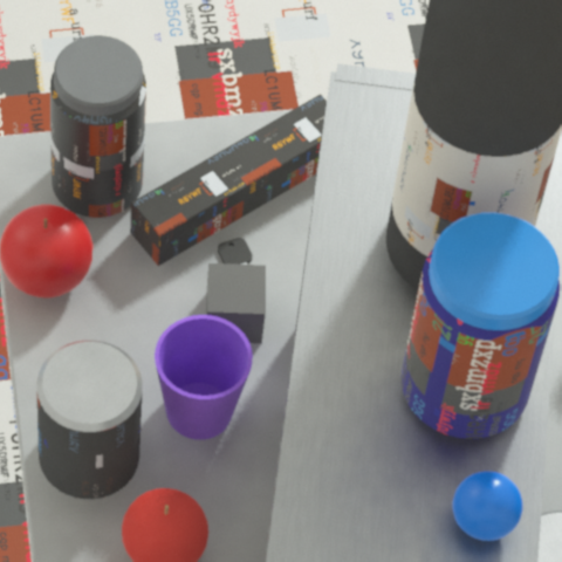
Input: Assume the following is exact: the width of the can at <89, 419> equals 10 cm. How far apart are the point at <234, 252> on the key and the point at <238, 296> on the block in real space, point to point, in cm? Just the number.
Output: 10
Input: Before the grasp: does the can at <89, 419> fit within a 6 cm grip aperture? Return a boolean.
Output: false
